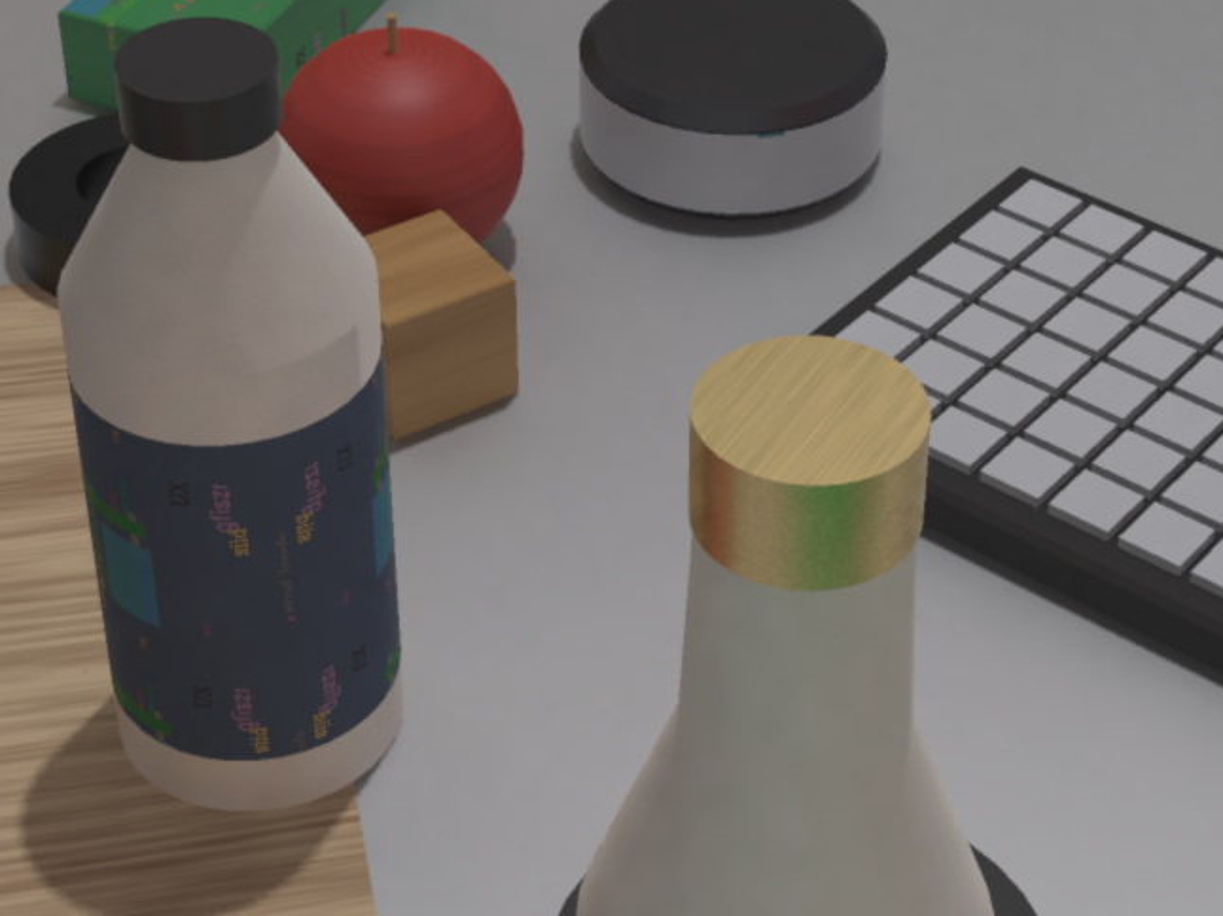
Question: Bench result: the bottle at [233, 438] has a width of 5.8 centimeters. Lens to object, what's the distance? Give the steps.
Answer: Actual span = 5.8 cm (from the question)
Edge pixels: (76, 424), (384, 403)
Span in the image = √((384 − 76)² + (424 − 403)²) = 309 px
Focal length ≈ 2970 px
Depth = focal length × actual span / span in the image = 2970 × 5.8 / 309 = 55.7 cm
